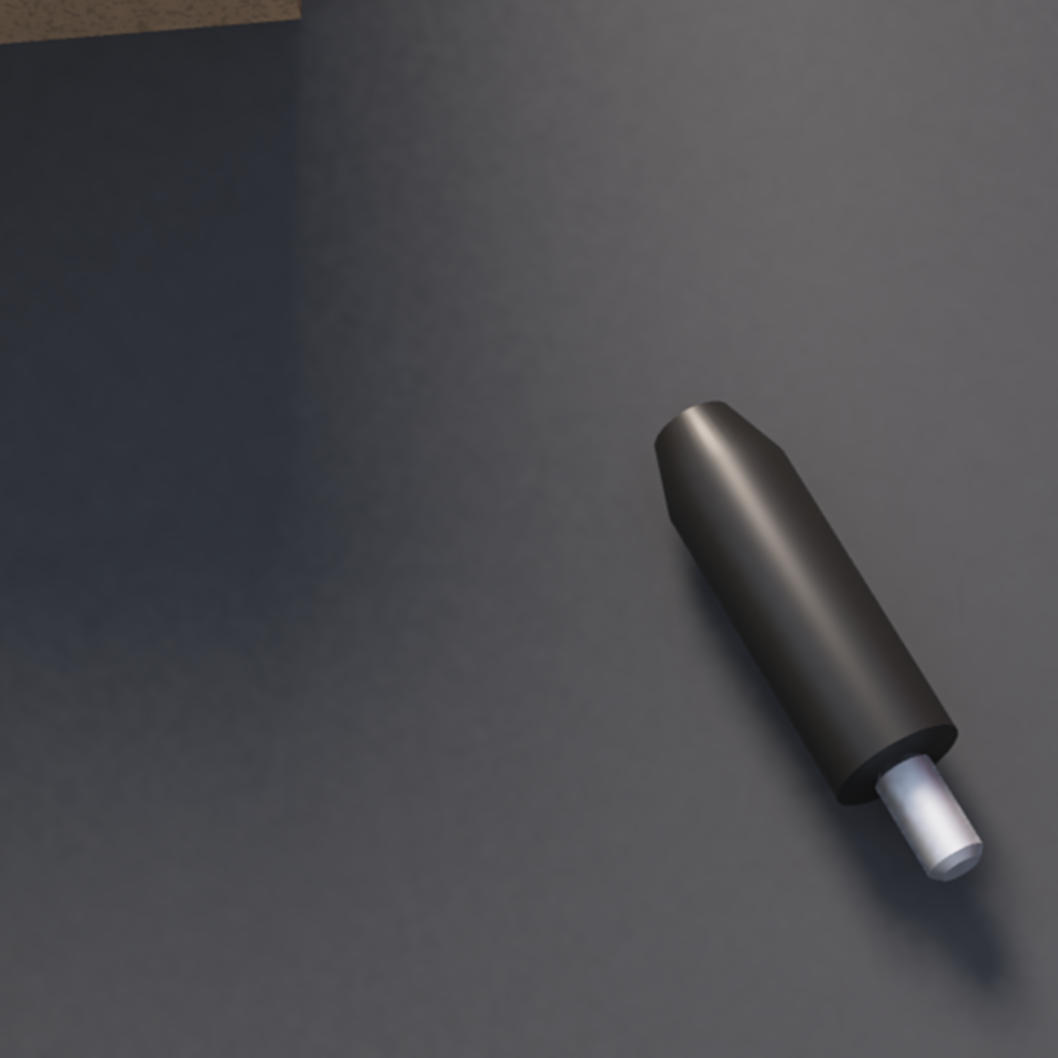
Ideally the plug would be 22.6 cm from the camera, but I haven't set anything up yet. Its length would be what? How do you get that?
Distance from the camera ≈ 26.0 cm
Edges: (685, 411), (962, 873)
Span in the image = √((962 − 685)² + (873 − 411)²) = 539 px
Focal length ≈ 2910 px
Real span = distance from the camera × span in the image / focal length = 26.0 × 539 / 2910 = 4.8 cm
